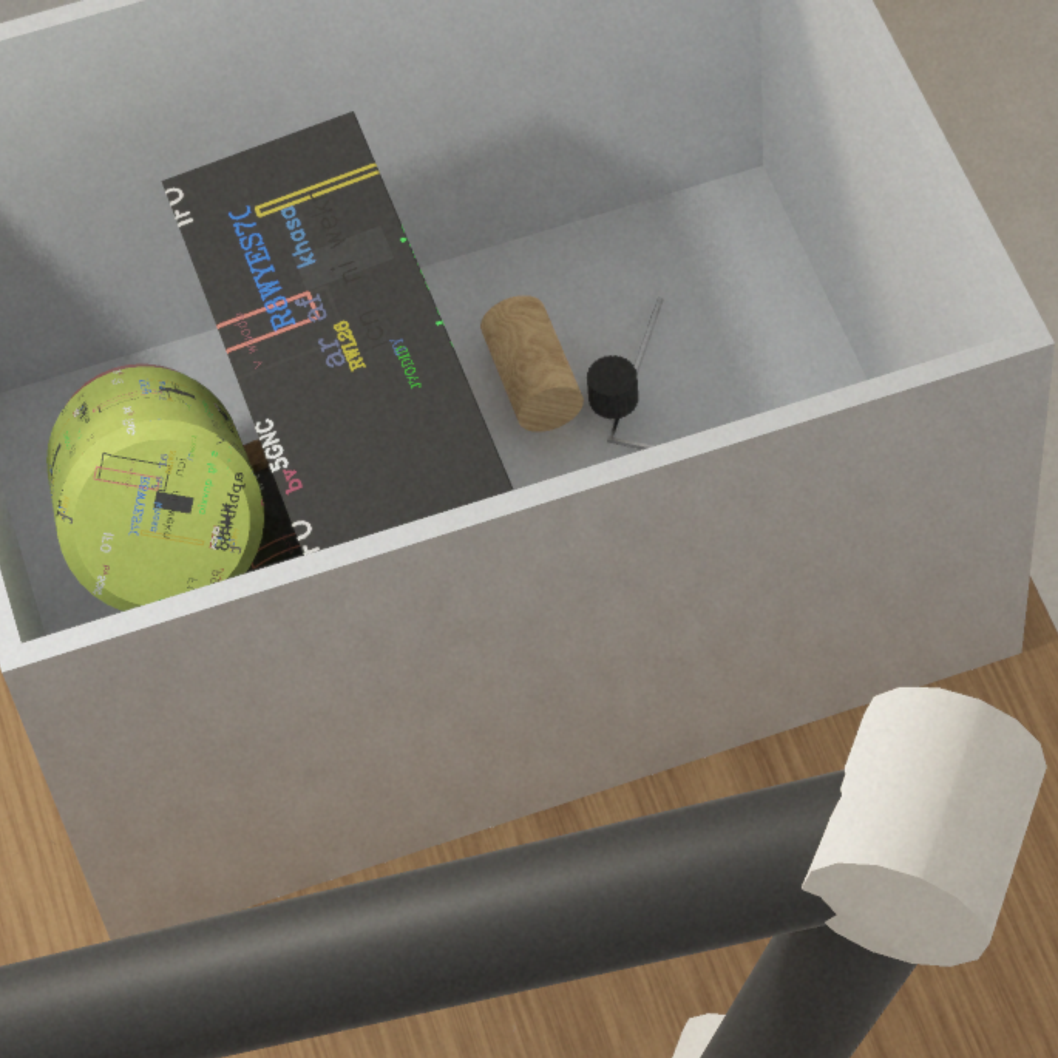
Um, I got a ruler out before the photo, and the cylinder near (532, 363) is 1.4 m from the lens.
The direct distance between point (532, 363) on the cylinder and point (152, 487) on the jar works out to 0.26 m.
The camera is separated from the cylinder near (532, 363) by 1.4 m.
